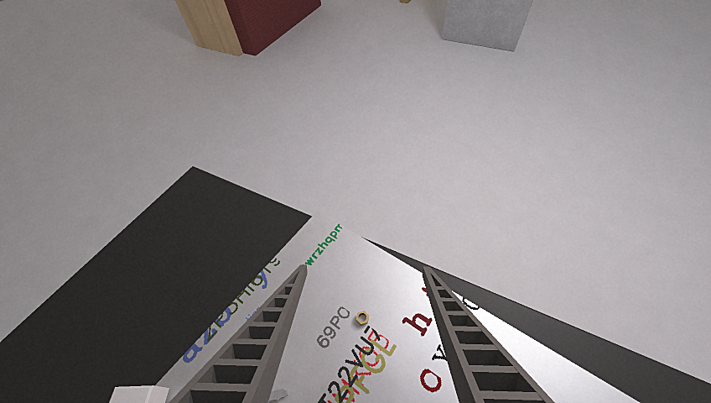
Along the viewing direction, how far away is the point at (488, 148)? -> 128.3 centimeters
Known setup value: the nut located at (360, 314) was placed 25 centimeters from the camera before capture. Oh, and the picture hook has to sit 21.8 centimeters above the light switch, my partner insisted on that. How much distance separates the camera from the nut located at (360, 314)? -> 25 centimeters
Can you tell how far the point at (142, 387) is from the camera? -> 21.1 centimeters
